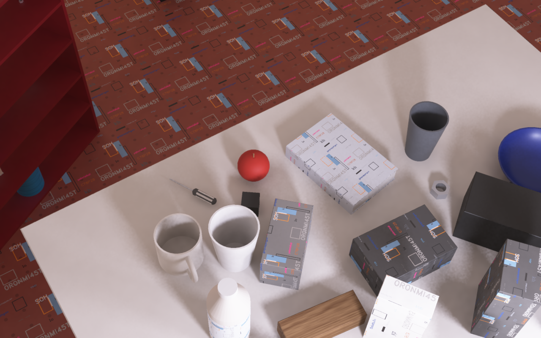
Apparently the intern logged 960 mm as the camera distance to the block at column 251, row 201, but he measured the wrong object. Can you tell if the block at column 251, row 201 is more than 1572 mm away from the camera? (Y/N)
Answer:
N
